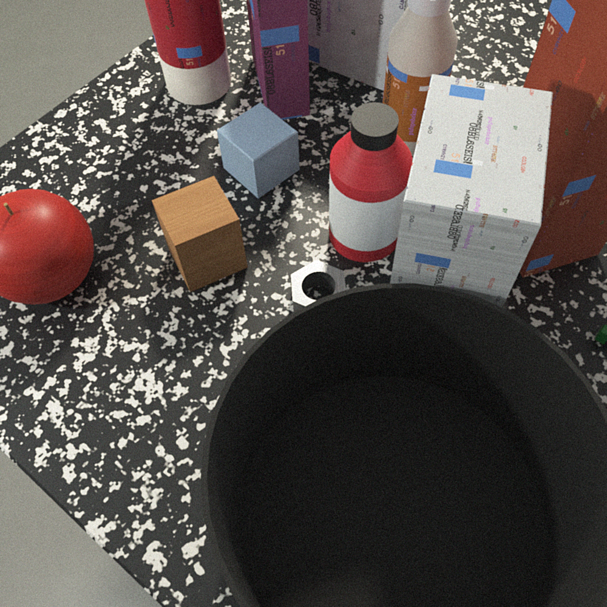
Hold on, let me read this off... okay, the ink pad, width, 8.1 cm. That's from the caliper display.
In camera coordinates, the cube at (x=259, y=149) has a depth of 50.6 cm.
